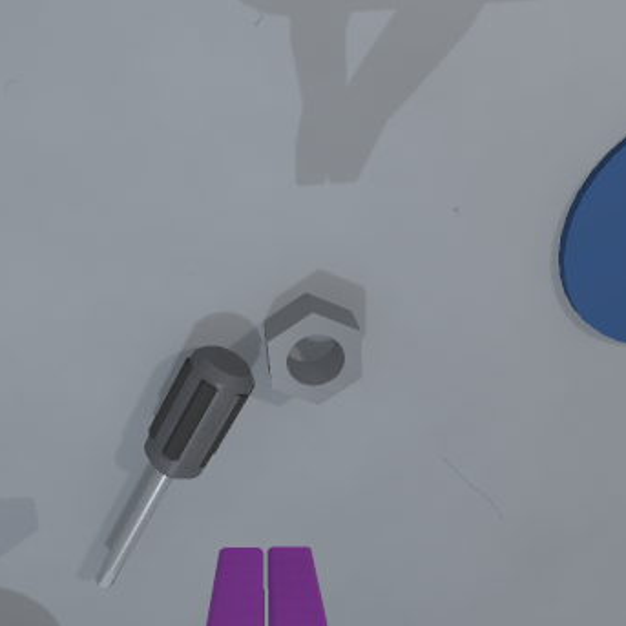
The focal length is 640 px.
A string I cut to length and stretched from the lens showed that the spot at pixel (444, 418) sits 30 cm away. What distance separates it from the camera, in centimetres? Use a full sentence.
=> The z-distance from the camera to the spot at pixel (444, 418) is 30 cm.
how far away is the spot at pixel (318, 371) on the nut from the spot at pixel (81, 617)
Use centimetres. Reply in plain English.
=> Straight-line distance, the spot at pixel (318, 371) on the nut to the spot at pixel (81, 617): 19.1 cm.
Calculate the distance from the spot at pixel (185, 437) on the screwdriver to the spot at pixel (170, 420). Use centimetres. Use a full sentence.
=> Measured in 3D, the distance from the spot at pixel (185, 437) on the screwdriver to the spot at pixel (170, 420) is 0.9 cm.
